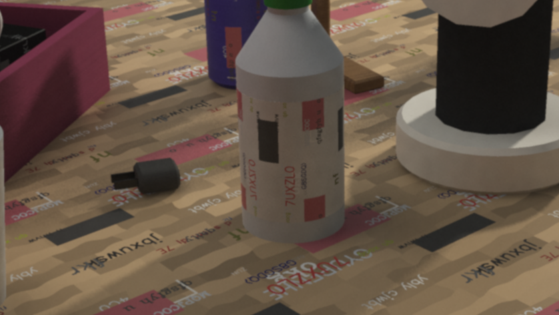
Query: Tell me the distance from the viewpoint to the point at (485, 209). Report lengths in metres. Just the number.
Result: 0.812
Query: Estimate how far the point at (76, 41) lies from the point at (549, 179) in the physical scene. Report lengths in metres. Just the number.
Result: 0.394
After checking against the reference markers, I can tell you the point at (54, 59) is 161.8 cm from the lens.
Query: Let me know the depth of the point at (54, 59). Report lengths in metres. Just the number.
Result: 1.618
